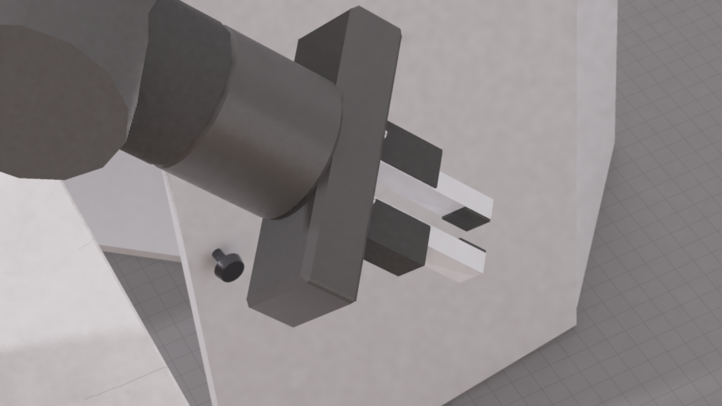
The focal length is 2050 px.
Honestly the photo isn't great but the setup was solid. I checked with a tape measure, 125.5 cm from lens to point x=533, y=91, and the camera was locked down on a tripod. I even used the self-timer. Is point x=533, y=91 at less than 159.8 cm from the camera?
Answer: Yes
